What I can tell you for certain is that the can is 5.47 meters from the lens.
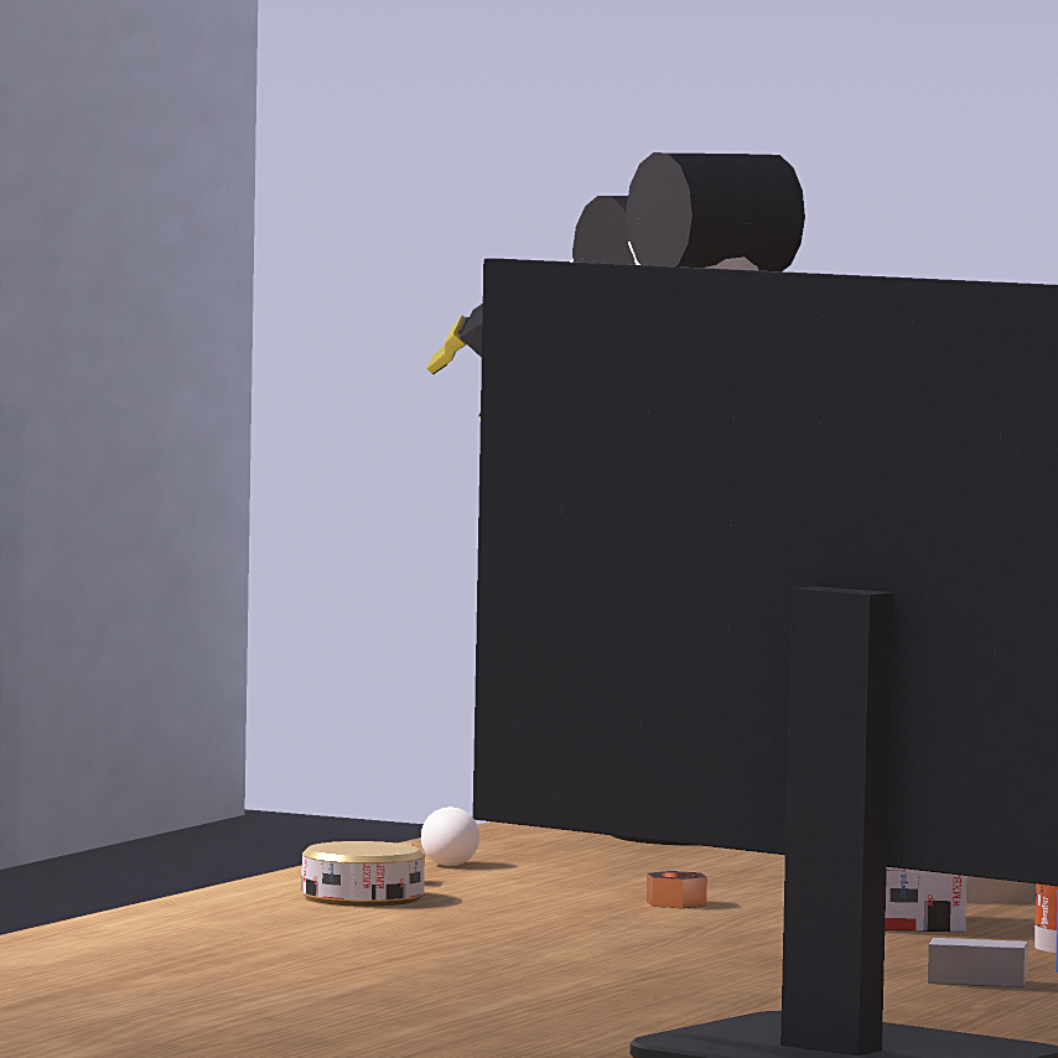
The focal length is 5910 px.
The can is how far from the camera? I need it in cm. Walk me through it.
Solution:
Distance from the camera ~ 547.0 cm, as given
No estimate is needed, so the answer is 547.0 cm.
